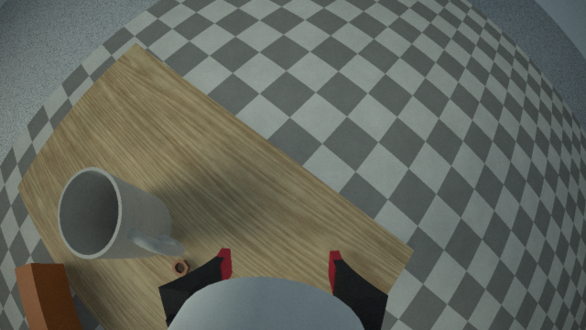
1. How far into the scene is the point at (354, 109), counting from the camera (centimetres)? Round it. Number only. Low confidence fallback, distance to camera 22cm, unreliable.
31
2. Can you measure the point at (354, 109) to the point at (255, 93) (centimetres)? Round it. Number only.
12
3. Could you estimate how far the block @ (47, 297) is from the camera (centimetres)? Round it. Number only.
16
